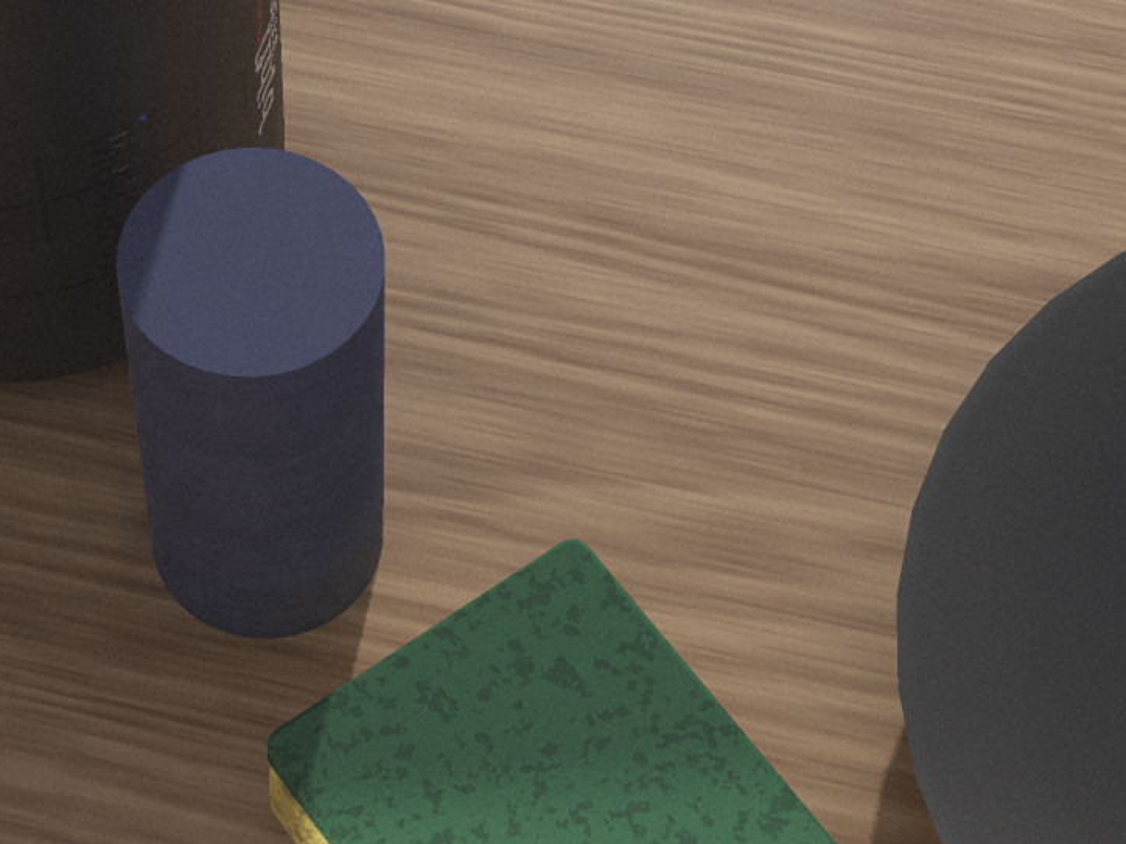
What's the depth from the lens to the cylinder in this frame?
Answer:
16.9 inches
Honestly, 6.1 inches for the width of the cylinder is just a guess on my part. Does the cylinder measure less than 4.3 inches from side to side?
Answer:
Yes
